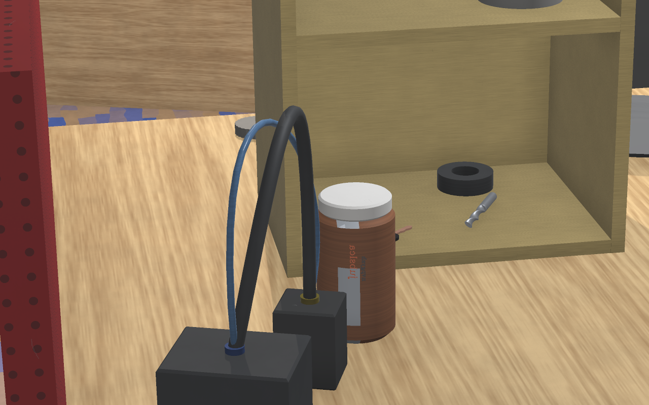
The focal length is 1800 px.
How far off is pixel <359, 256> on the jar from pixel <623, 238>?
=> 1.2 ft
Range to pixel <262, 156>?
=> 6.6 ft
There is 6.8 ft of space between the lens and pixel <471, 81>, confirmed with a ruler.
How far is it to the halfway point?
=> 3.4 ft
